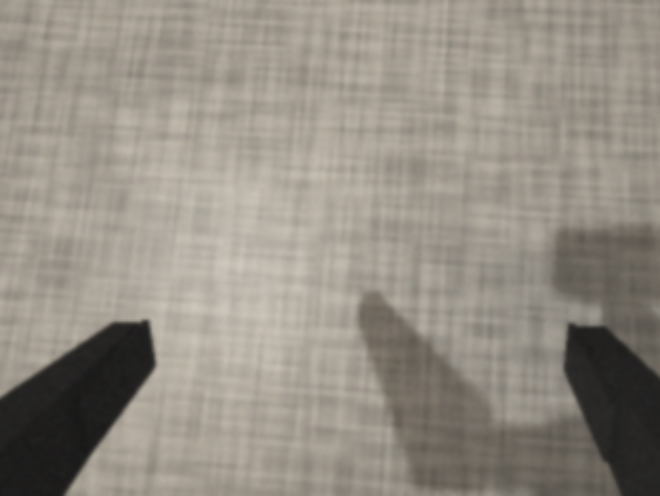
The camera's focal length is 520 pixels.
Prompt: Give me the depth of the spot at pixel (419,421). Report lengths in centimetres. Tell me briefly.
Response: In camera coordinates, the spot at pixel (419,421) has a depth of 19 cm.

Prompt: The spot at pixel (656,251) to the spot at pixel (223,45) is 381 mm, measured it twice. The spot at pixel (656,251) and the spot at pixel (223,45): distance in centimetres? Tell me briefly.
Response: Between the spot at pixel (656,251) and the spot at pixel (223,45), the distance is 38.1 cm.

